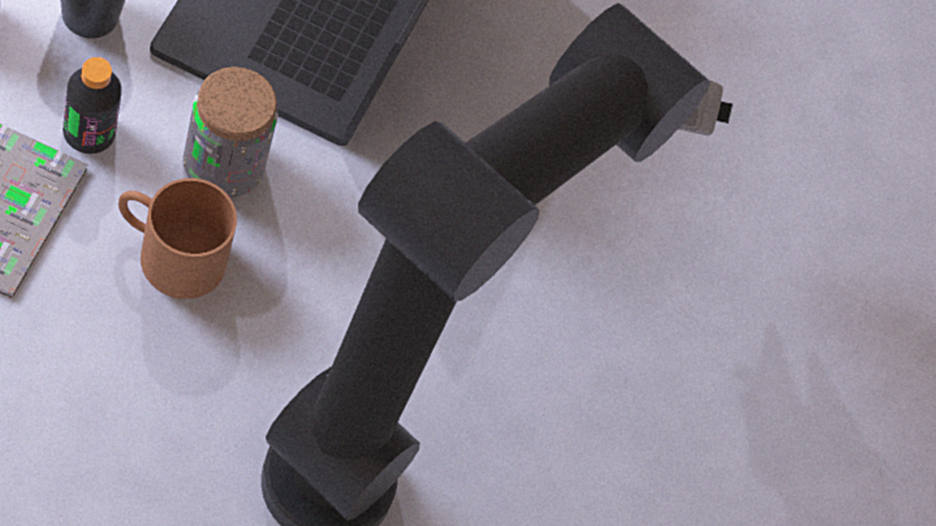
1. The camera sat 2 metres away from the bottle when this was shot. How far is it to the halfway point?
1 metre
